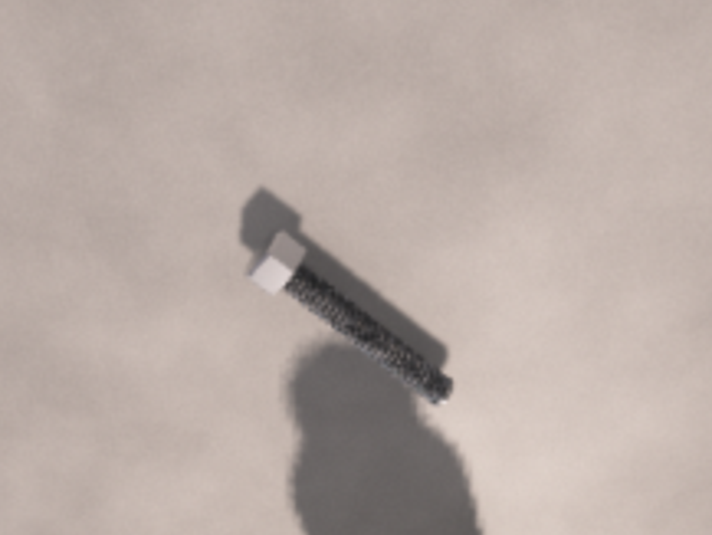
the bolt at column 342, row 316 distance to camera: 7.3 in.
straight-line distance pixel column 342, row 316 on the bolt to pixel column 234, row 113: 2 in.
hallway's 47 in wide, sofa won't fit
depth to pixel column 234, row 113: 7 in.
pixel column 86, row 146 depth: 7.1 in.
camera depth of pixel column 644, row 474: 8.5 in.
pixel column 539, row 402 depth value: 8.1 in.
